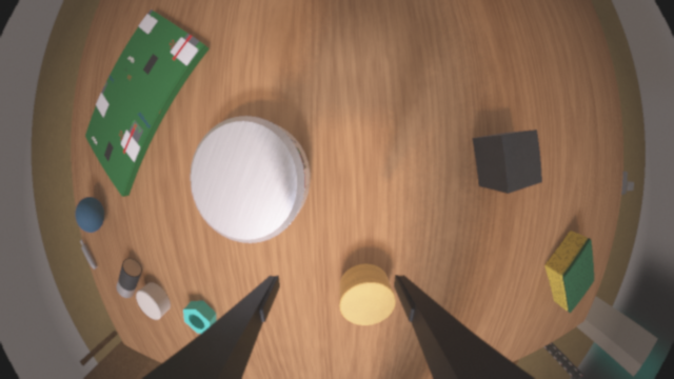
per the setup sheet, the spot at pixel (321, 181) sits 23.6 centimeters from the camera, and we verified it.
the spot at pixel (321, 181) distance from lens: 23.6 centimeters
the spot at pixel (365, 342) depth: 26.7 centimeters
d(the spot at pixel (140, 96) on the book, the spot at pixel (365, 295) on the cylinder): 36.7 centimeters
